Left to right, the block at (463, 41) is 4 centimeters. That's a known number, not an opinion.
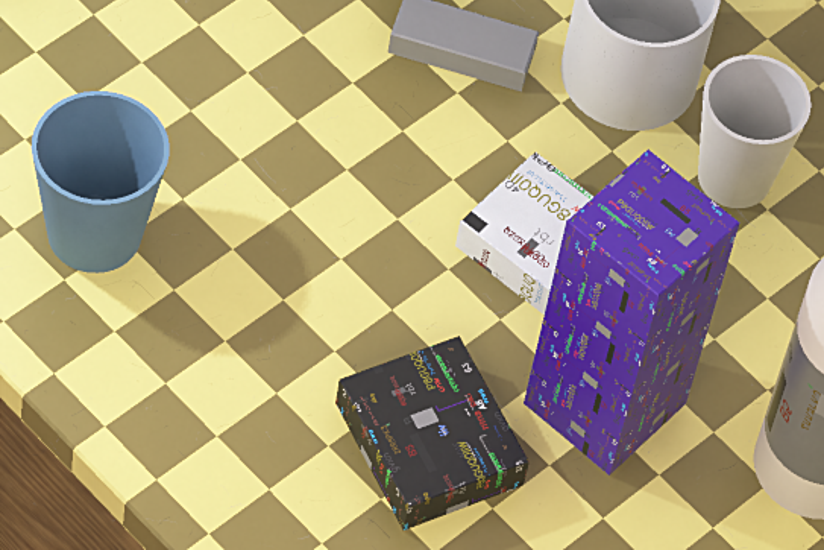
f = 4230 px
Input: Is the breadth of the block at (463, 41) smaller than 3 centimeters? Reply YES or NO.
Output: NO
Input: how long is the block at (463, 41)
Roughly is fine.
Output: Roughly 9 centimeters
